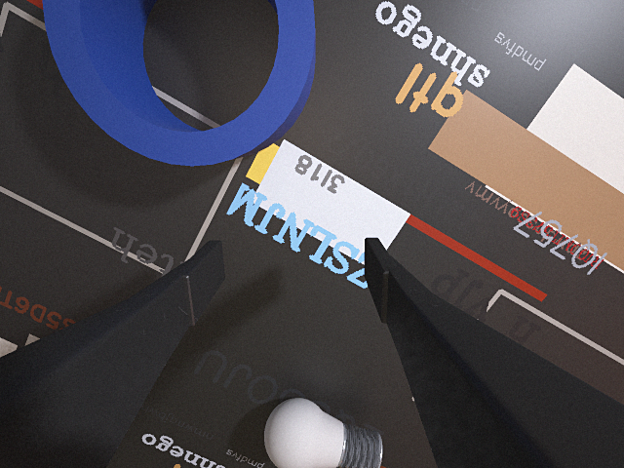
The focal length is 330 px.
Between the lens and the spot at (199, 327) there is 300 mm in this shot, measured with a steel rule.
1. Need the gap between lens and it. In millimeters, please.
That's 300 mm.
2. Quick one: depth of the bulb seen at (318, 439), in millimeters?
275 mm.
